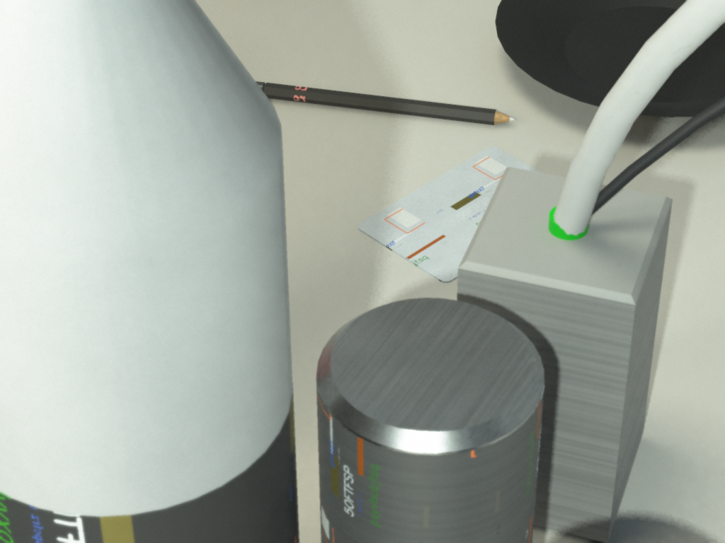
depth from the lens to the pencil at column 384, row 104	0.83 m
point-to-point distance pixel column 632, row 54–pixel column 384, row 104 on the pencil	0.13 m
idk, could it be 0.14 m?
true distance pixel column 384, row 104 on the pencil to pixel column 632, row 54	0.13 m
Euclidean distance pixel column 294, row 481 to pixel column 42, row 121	0.14 m
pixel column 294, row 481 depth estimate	0.48 m
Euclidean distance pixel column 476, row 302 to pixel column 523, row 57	0.29 m
